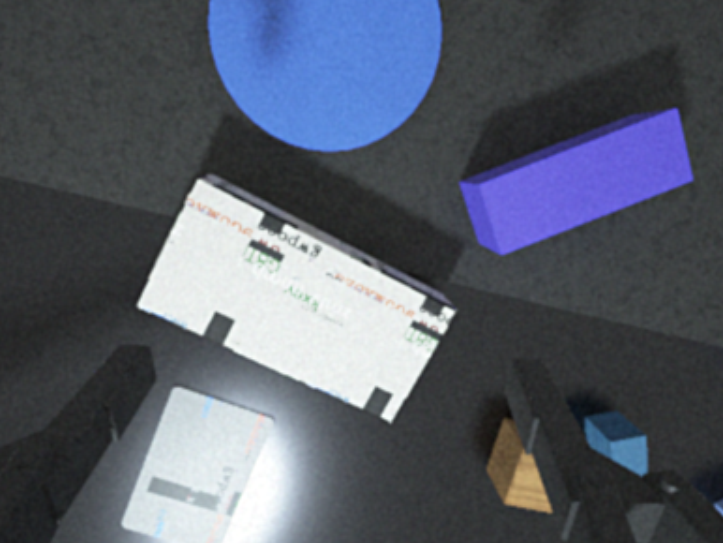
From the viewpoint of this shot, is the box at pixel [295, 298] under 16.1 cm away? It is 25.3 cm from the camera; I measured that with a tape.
no
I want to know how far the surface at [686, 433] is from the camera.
32.9 cm
